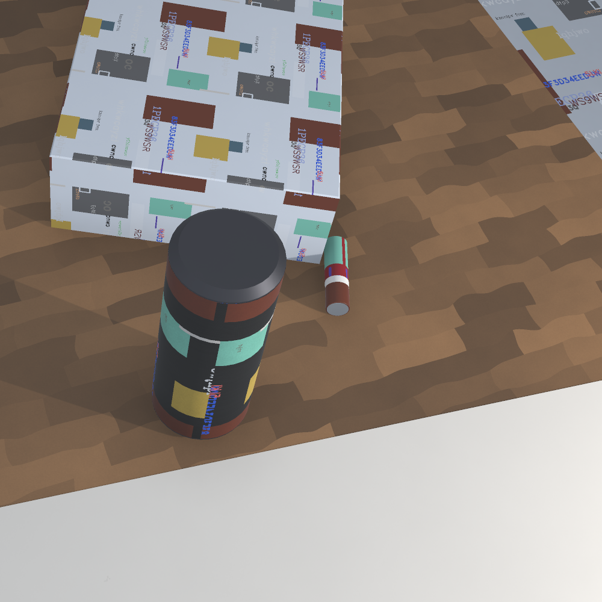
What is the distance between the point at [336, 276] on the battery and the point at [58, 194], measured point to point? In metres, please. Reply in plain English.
The point at [336, 276] on the battery and the point at [58, 194] are 0.168 metres apart.
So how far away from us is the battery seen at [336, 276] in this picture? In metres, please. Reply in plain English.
The battery seen at [336, 276] has a depth from the camera of 0.621 metres.
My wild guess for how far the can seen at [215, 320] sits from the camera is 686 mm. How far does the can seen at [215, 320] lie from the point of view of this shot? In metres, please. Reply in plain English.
The scene depth at the can seen at [215, 320] is 0.465 metres.
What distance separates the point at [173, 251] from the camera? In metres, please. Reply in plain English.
The point at [173, 251] sits 0.462 metres from the camera.
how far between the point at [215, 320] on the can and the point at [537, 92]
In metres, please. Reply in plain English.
The Euclidean distance from the point at [215, 320] on the can to the point at [537, 92] measures 0.406 metres.
